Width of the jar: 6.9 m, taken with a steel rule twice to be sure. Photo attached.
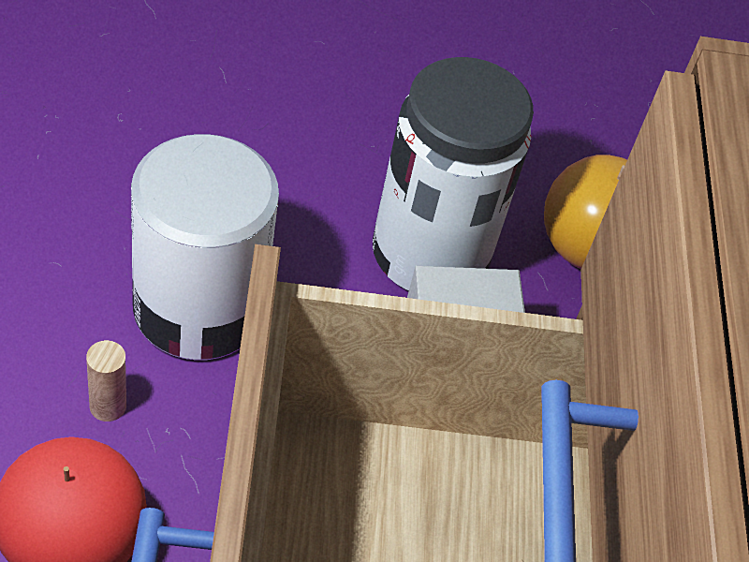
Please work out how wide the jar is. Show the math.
6.9 m can't be right, so I'll go by the picture.
Depth: about 74.3 cm
Edges: (388, 162), (514, 189)
Size in pixels = sqrt((514 - 388)^2 + (189 - 162)^2) = 129 px
Focal length: about 1370 px
Physical size = depth * size in pixels / focal length = 74.3 * 129 / 1370 = 7.0 cm
